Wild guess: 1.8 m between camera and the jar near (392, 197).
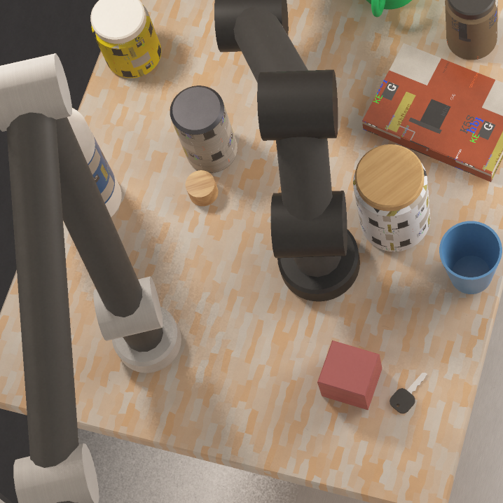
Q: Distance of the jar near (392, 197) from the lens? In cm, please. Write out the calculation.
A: Physical span ≈ 8.5 cm
Opposite edges: (356, 200), (428, 195)
Apparent span = √((428 − 356)² + (200 − 195)²) = 72 px
Focal length ≈ 1580 px
Depth = focal length × physical span ÷ apparent span = 1580 × 8.5 ÷ 72 = 186.5 cm
